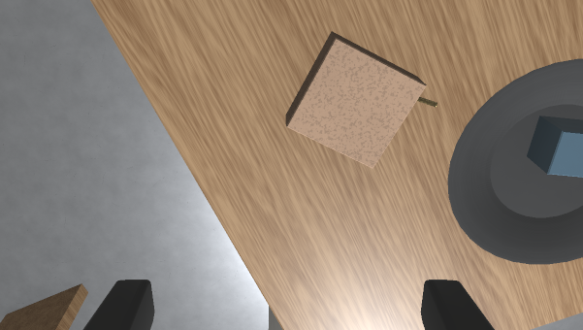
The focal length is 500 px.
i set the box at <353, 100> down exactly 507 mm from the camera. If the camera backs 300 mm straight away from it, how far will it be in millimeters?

807 mm.

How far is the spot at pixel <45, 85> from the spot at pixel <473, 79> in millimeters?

1741 mm.

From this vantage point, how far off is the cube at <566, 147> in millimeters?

519 mm.

